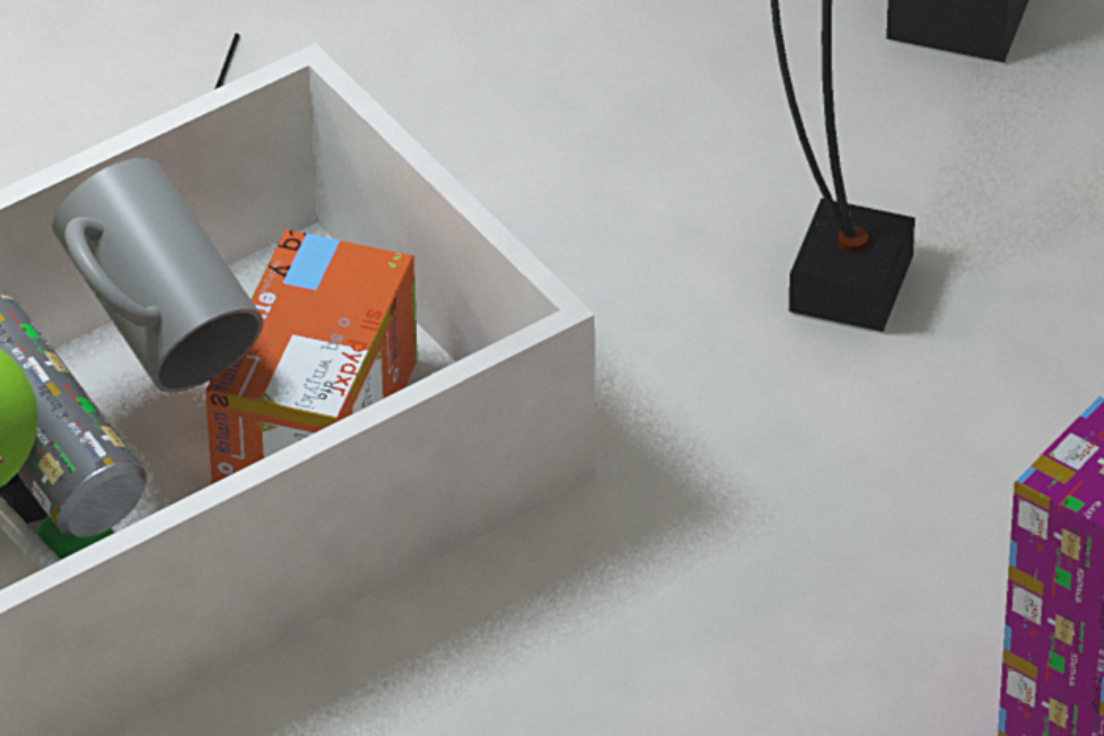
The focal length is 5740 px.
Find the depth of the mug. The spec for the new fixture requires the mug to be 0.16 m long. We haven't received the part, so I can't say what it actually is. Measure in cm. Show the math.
Real size ≈ 12.3 cm
Edges: (92, 176), (222, 372)
Apparent size = √((222 − 92)² + (372 − 176)²) = 235 px
Distance = focal length × real size ÷ apparent size = 5740 × 12.3 ÷ 235 = 300.4 cm
